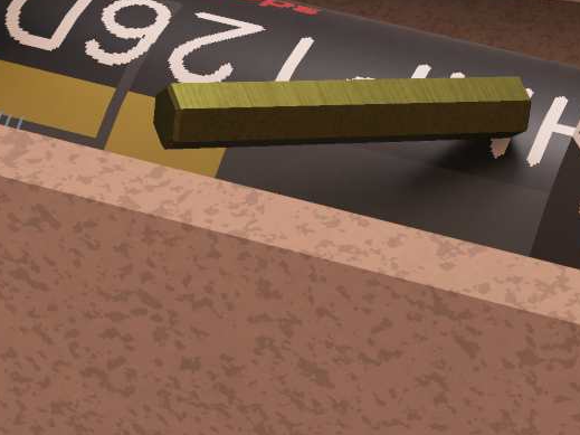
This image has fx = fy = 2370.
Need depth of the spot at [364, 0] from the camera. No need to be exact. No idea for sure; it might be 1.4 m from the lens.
Approx. 0.49 m.
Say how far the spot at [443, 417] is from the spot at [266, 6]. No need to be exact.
Approx. 0.17 m.
